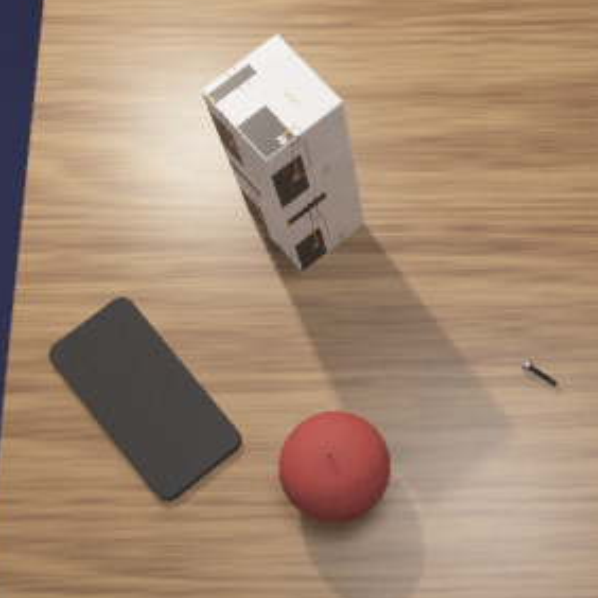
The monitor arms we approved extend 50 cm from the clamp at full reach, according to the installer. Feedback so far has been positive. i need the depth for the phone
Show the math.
Physical size ≈ 7.7 cm
Opposite edges: (104, 430), (183, 366)
Size in pixels = √((183 − 104)² + (430 − 366)²) = 102 px
Focal length ≈ 1170 px
Distance = focal length × physical size ÷ size in pixels = 1170 × 7.7 ÷ 102 = 88.3 cm
